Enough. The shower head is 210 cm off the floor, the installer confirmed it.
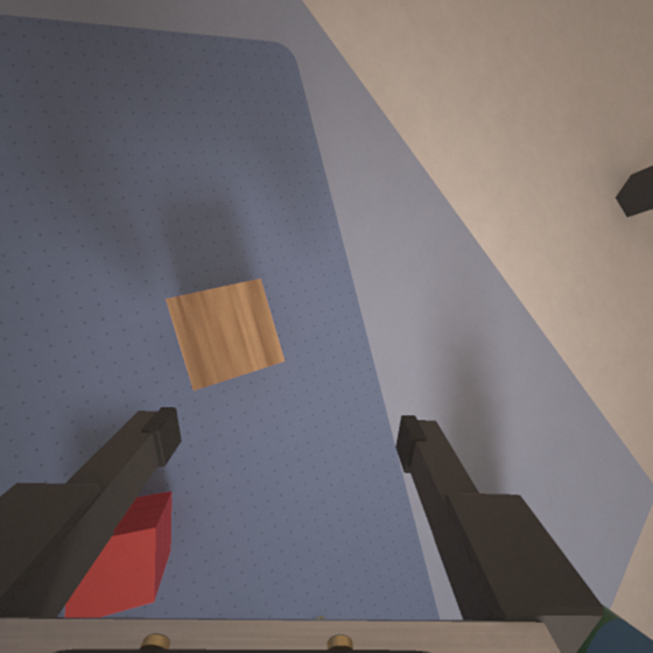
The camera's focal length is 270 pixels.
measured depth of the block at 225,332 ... 13.9 cm
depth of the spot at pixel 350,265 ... 21.8 cm
